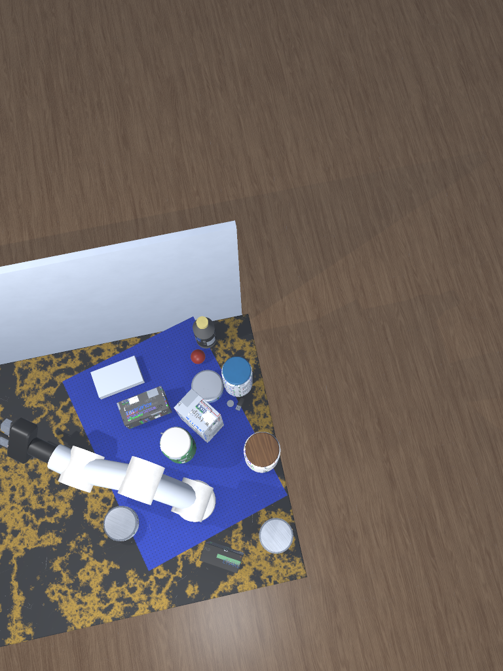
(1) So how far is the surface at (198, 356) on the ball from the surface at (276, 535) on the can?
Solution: 0.5 meters
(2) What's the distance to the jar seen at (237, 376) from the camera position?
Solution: 1.64 meters
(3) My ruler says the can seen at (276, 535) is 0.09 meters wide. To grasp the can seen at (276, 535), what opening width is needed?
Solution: 0.09 meters
